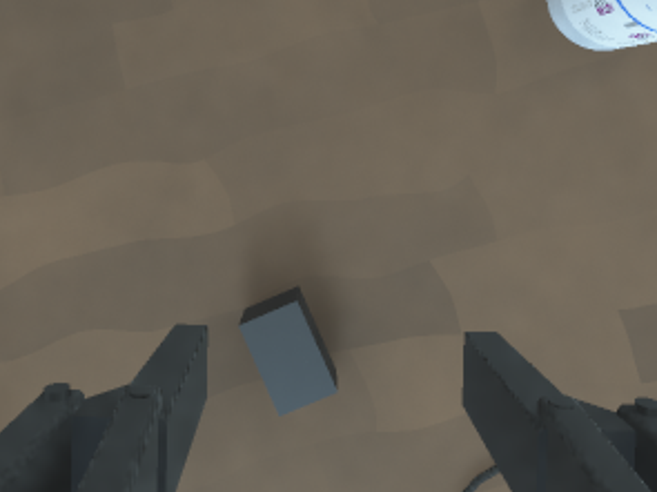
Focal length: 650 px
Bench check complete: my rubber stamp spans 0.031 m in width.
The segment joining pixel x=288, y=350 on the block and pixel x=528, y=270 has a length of 0.108 m.
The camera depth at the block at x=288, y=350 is 0.271 m.
